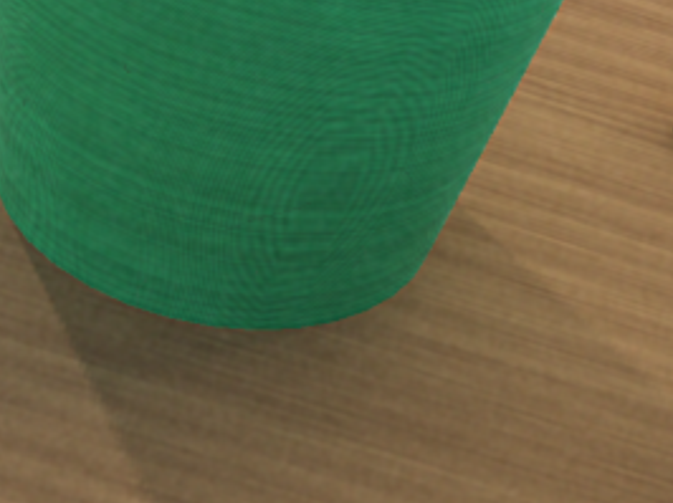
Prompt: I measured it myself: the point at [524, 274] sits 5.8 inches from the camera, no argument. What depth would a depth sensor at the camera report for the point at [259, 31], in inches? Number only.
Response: 4.2

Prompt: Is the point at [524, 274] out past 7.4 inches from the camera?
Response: No.

